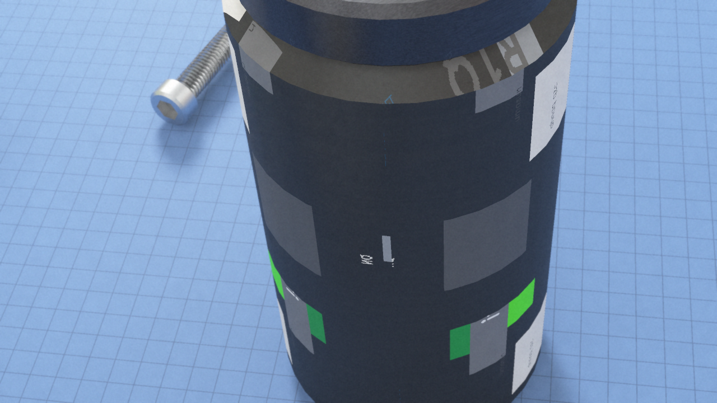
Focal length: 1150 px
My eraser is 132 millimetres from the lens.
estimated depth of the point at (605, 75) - 411 millimetres
